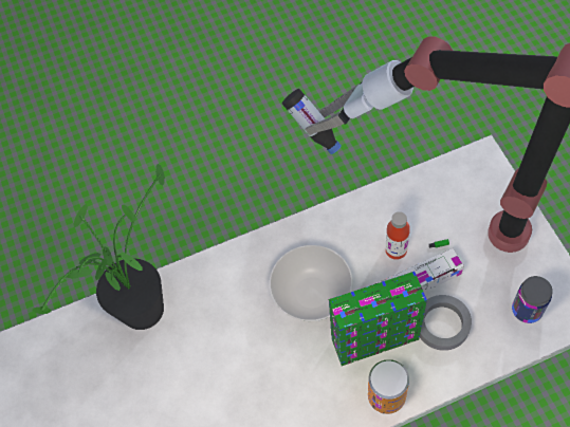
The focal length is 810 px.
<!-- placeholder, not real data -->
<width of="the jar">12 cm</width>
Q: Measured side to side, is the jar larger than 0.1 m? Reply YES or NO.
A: NO.
